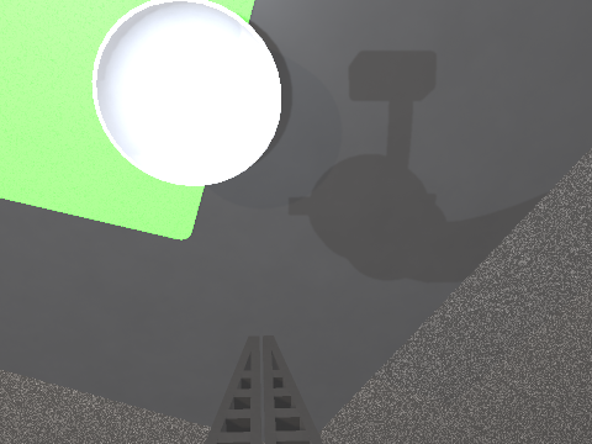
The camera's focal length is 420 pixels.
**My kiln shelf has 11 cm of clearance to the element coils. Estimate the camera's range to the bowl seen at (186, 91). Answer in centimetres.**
37.5

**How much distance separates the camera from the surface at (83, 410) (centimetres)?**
172.8

